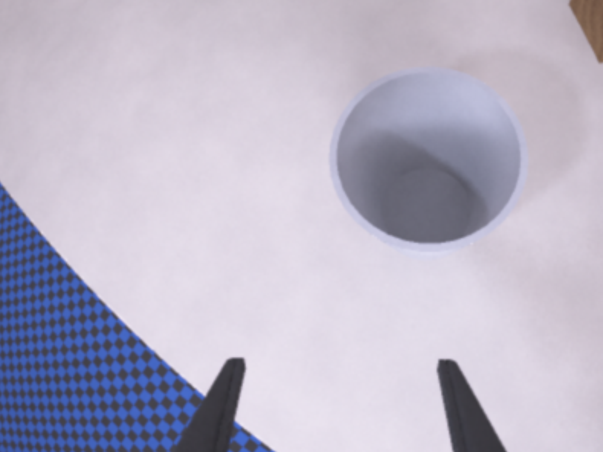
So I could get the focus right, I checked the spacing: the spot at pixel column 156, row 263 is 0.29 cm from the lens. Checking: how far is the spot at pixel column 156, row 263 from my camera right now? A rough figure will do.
I think there's been a mix-up: it looks like 0.29m, not 0.29 cm.

